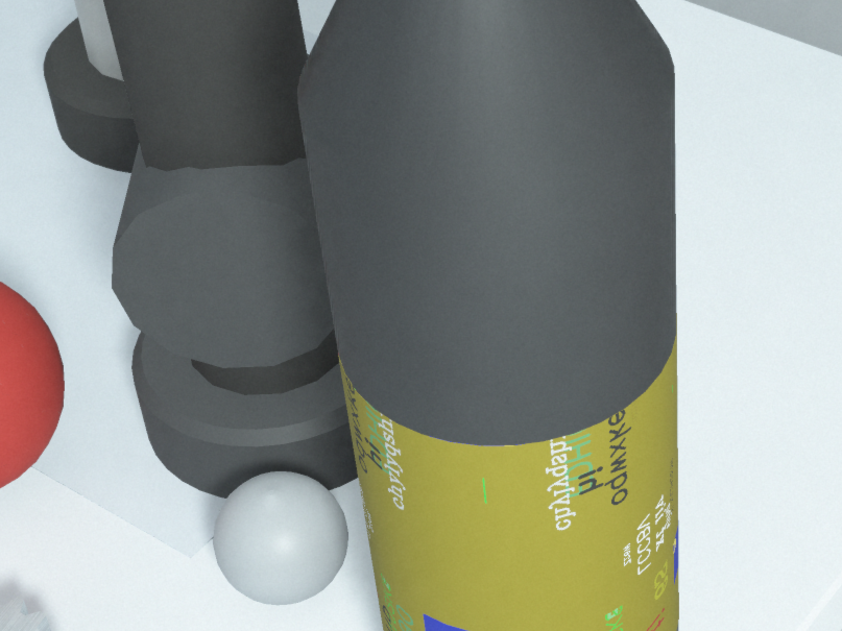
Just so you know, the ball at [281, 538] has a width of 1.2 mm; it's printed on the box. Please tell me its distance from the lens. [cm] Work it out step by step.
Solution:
1.2 mm can't be right, so I'll go by the picture.
Actual span ≈ 4.2 cm
Endpoints: (213, 538), (347, 538)
Apparent span = 347 − 213 = 134 px
Focal length ≈ 2040 px
Distance = focal length × actual span / apparent span = 2040 × 4.2 / 134 = 63.9 cm
